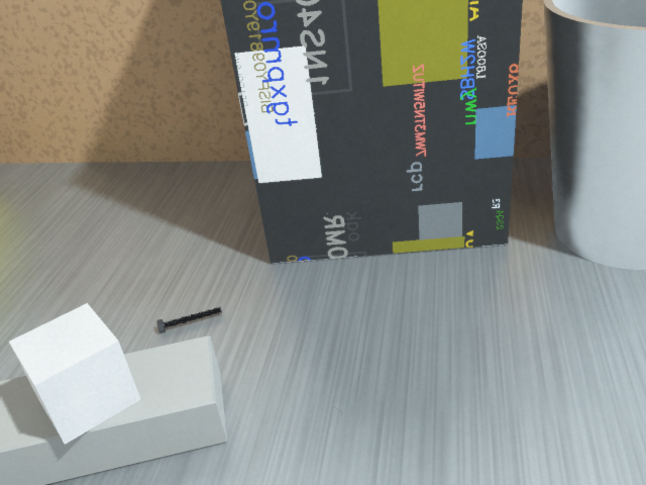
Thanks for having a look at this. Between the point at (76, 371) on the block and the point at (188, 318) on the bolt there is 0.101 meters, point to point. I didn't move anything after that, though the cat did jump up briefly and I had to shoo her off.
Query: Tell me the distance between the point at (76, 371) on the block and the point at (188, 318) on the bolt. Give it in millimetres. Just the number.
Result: 101
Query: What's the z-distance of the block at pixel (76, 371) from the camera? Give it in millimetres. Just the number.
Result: 237
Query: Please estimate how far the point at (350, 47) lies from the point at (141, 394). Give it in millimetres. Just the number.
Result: 181
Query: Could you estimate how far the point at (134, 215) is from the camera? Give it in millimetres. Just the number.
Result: 441
